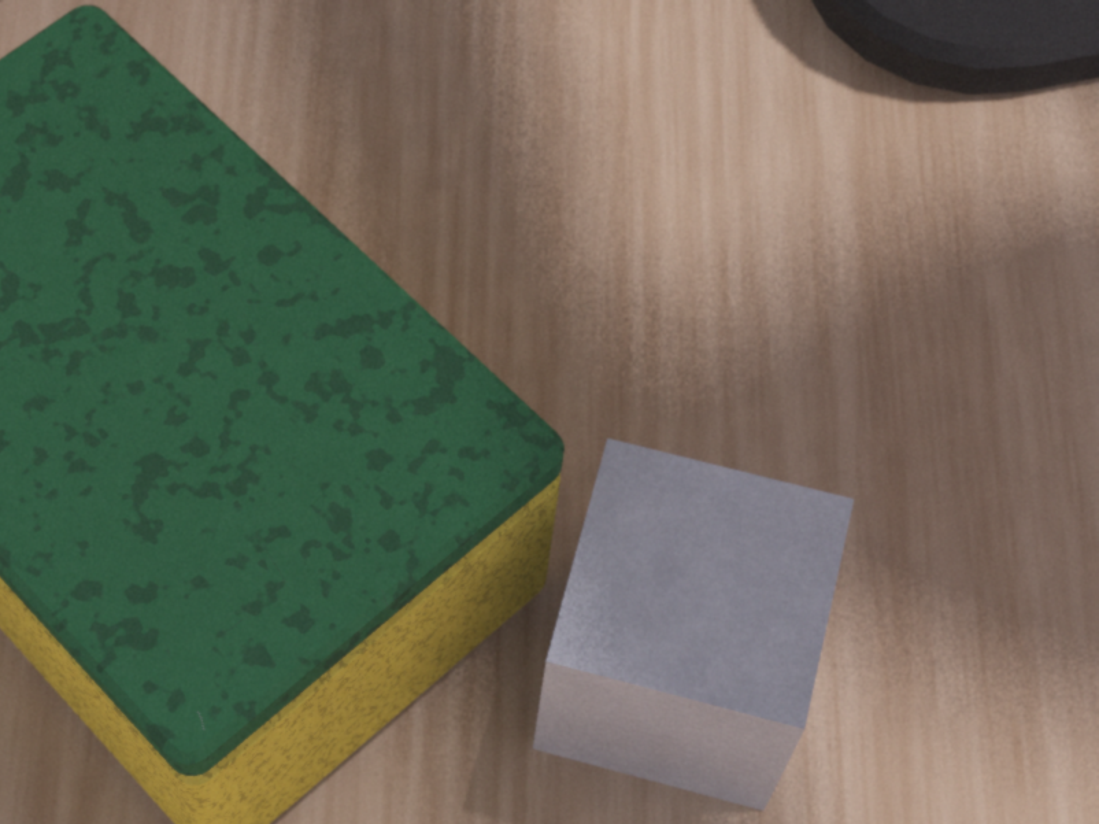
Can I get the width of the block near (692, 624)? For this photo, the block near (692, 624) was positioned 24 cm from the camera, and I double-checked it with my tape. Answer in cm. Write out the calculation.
Distance from the camera = 24.0 cm (from the question)
Opposite edges: (564, 593), (819, 657)
Apparent size = √((819 − 564)² + (657 − 593)²) = 263 px
Focal length ≈ 2030 px
True size = distance from the camera × apparent size ÷ focal length = 24.0 × 263 ÷ 2030 = 3.1 cm
